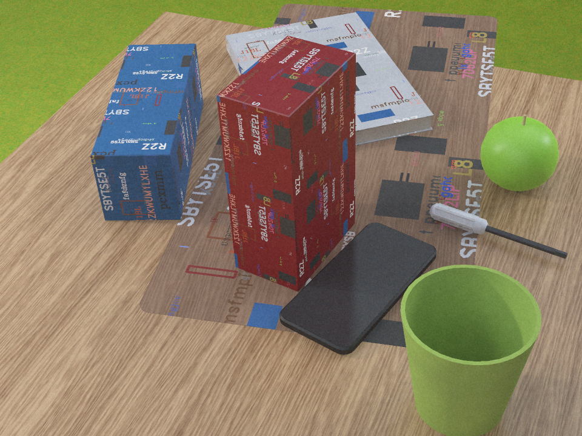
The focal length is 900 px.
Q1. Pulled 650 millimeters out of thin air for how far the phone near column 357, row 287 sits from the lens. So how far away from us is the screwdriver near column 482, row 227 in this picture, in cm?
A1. 78.4

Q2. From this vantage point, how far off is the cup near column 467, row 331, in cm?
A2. 65.7

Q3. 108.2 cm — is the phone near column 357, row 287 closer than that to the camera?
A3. Yes

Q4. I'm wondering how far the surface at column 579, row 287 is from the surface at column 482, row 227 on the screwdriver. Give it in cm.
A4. 9.6

